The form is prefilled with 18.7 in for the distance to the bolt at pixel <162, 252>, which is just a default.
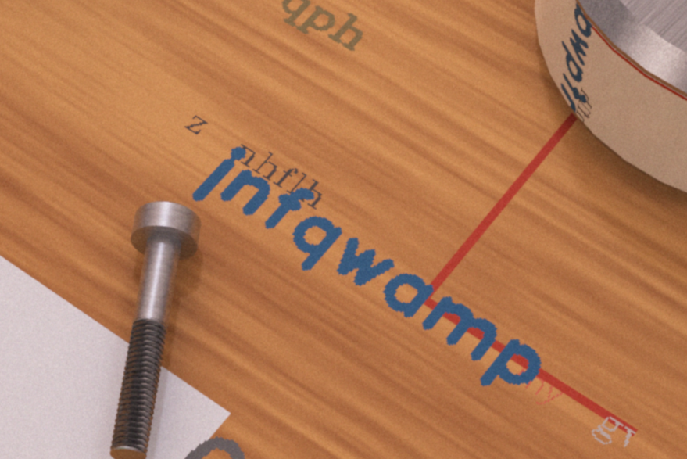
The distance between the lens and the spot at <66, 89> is 13.7 in.
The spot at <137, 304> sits 12.5 in from the camera.
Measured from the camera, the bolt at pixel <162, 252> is 12.6 in away.
